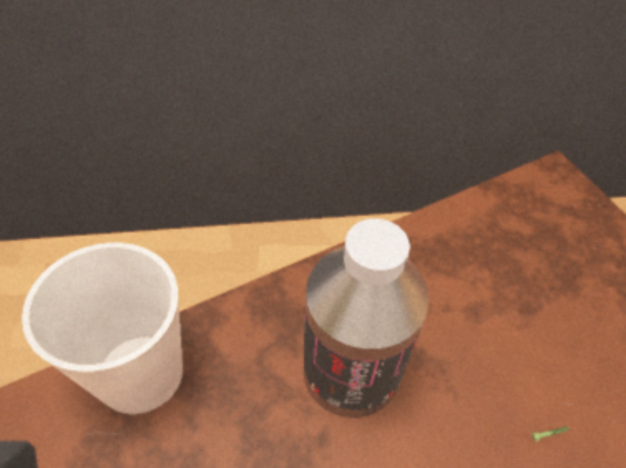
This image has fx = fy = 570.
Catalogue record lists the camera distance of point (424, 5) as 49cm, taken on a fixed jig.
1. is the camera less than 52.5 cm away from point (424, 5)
Yes.
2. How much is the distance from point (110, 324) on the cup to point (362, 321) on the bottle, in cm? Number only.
14.9
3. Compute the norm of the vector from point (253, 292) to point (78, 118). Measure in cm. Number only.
30.4
